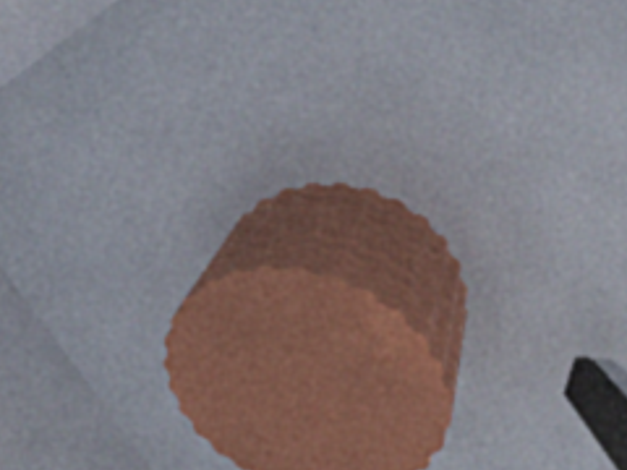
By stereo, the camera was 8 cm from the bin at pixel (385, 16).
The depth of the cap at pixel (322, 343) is 7.7 cm.
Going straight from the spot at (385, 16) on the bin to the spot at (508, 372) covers 4.5 cm.
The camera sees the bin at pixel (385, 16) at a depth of 8 cm.
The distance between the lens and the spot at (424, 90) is 8.3 cm.
